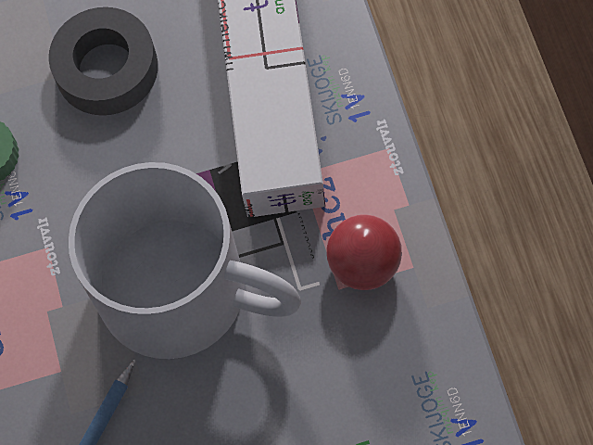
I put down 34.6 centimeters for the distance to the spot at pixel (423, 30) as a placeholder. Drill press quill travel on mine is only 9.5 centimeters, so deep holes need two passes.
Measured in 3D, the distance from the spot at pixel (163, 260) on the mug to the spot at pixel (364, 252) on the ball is 11.5 centimeters.
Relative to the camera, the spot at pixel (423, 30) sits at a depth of 187.2 centimeters.
